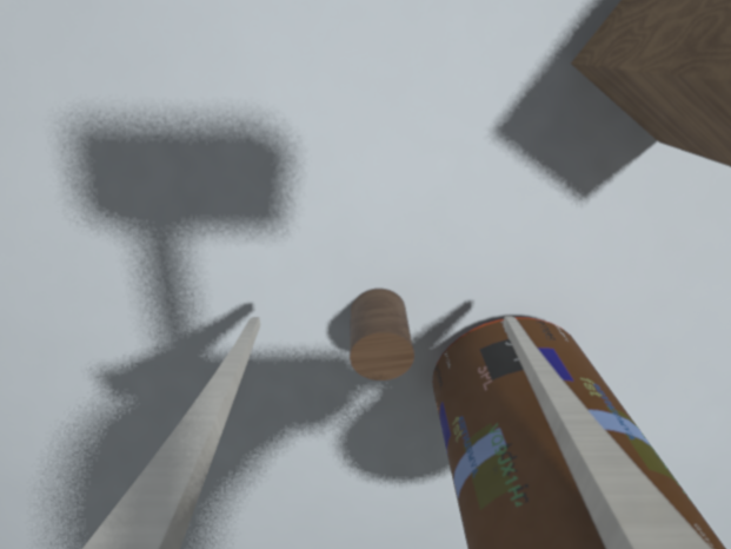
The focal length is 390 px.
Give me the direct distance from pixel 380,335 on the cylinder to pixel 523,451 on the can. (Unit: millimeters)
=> 54
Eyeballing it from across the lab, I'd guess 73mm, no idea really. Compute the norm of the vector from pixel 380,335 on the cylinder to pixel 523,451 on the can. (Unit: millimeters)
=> 54
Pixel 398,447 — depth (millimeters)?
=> 206
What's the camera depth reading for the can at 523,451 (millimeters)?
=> 112
